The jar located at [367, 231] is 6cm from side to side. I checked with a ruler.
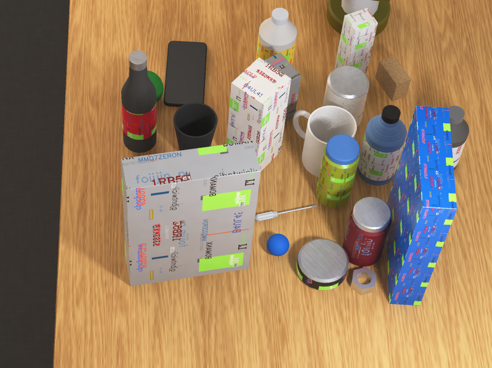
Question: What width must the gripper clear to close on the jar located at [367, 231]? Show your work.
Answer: Physical size ≈ 6.0 cm (your figure)
No estimate is needed, so the answer is 6.0 cm.
